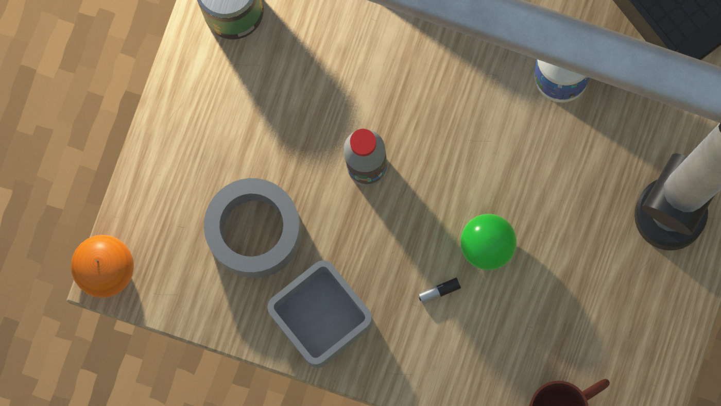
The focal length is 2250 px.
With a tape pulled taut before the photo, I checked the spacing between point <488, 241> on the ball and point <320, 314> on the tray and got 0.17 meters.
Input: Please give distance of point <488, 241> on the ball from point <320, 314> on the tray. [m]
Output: Straight line: 0.17 meters.
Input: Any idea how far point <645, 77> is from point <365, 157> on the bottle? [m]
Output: 0.44 meters
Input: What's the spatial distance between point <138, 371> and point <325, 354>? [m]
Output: Straight line: 0.61 meters.
